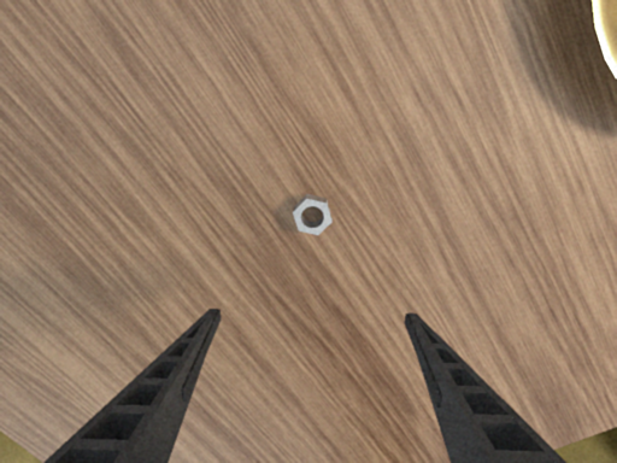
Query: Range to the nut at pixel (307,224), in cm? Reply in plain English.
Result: Estimated at 19.6 cm.
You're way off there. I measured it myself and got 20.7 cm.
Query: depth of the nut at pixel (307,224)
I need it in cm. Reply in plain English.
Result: The camera is 20.7 cm from the nut at pixel (307,224).
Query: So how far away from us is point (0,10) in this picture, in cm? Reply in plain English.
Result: The depth is 17.6 cm.
